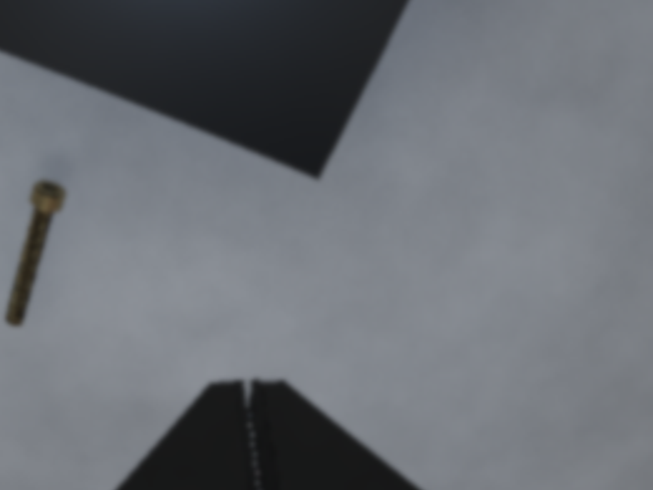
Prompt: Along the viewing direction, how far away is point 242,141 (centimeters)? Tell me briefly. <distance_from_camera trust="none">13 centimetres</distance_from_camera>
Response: Estimated at 10.8 centimetres.

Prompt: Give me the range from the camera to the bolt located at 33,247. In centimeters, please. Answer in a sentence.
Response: It's roughly 13.7 centimetres from the lens.

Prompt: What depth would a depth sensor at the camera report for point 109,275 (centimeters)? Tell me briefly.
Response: About 14.9 centimetres from the camera.

